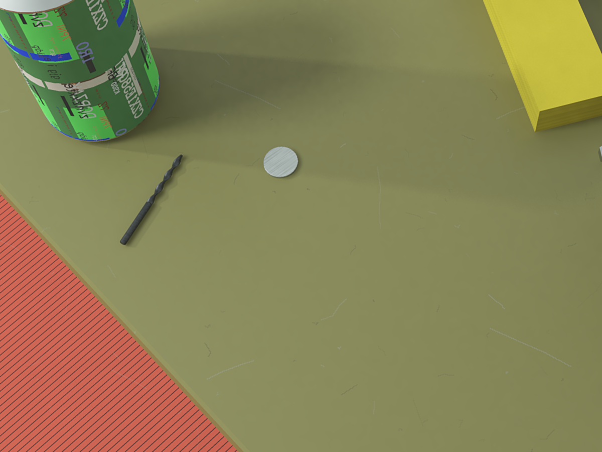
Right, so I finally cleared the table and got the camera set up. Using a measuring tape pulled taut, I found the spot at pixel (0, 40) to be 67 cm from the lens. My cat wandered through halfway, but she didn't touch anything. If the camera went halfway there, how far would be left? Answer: 33.5 cm
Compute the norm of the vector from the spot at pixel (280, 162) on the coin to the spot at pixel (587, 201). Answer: approx. 17 cm
